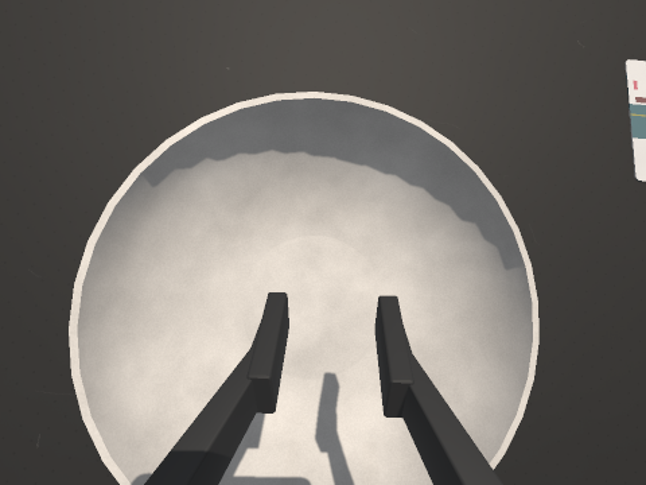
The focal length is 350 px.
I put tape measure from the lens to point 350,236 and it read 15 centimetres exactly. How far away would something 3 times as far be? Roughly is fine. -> 45 centimetres.
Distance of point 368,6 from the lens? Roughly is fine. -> 17 centimetres.
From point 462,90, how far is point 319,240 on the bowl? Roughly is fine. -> 10 centimetres.
